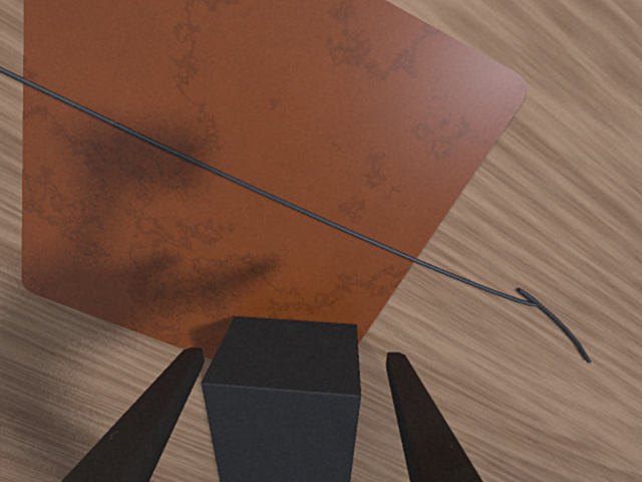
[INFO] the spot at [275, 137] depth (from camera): 17.9 centimetres
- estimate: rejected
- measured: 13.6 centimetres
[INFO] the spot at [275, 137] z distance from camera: 13.6 centimetres
